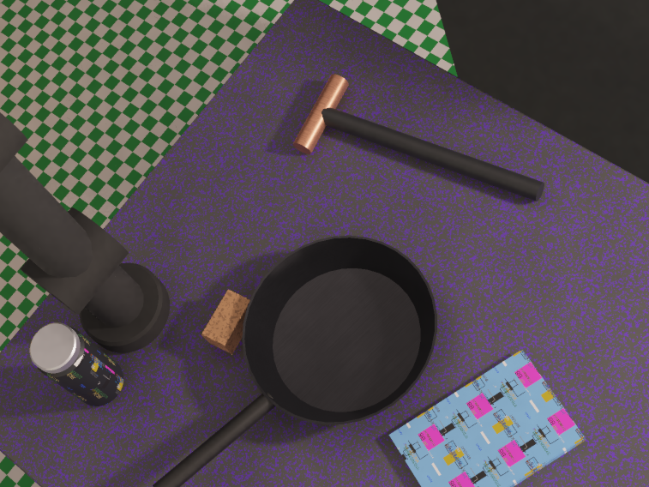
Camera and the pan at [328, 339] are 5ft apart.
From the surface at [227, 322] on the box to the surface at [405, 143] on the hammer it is 1ft.
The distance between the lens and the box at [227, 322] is 5ft.
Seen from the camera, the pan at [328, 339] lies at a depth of 5ft.
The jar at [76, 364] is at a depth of 5ft.
